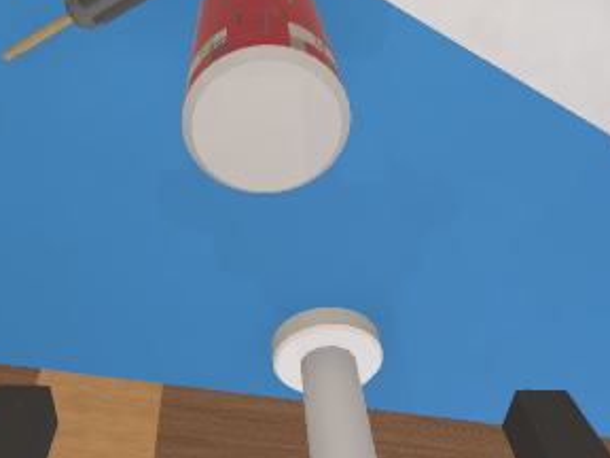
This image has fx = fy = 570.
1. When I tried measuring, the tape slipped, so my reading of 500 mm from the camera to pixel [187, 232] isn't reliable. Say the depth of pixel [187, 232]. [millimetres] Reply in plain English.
Seen from the camera, pixel [187, 232] lies at a depth of 402 mm.
